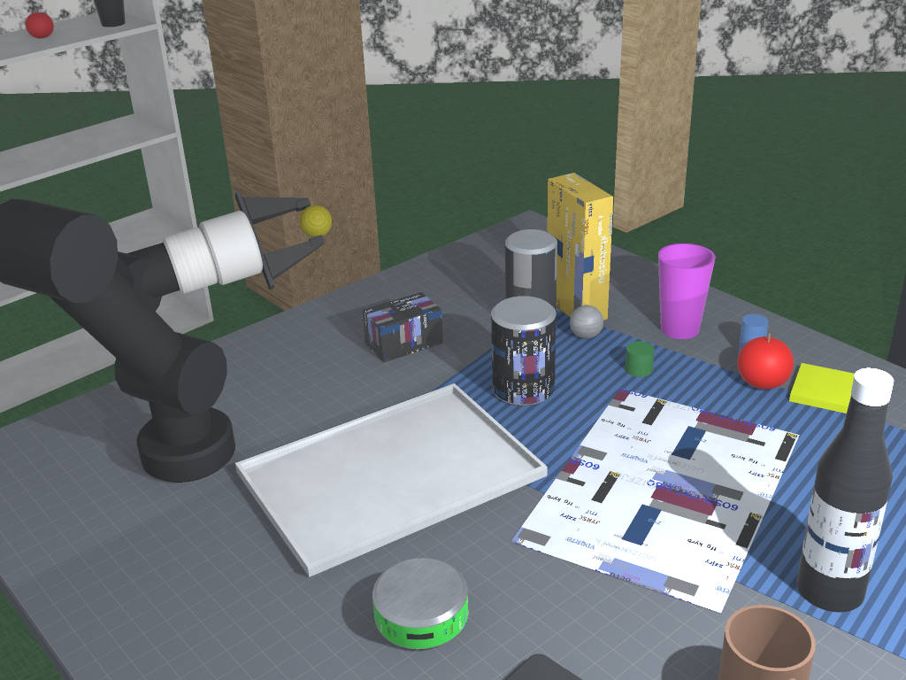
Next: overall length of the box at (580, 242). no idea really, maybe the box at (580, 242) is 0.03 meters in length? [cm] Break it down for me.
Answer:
Depth ~ 135.8 cm
Edge pixels: (580, 176), (580, 305)
Size in pixels = 305 - 176 = 129 px
Focal length ~ 1060 px
True size = depth * size in pixels / focal length = 135.8 * 129 / 1060 = 16.5 cm
